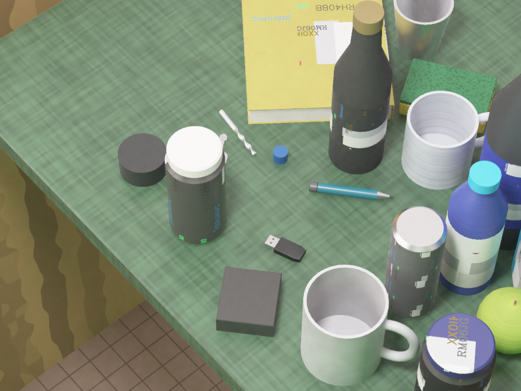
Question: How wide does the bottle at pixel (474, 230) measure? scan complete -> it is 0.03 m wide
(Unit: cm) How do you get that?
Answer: True span: about 3.0 cm, as given
No estimate is needed, so the answer is 3.0 cm.
